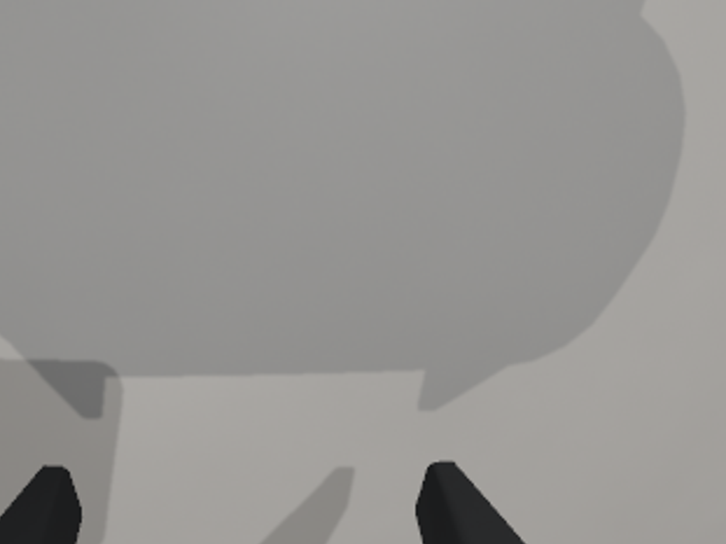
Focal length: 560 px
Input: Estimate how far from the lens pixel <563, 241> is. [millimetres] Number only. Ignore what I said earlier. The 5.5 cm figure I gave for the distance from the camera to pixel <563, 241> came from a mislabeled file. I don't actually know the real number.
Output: 93
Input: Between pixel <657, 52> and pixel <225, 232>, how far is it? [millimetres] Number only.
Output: 76
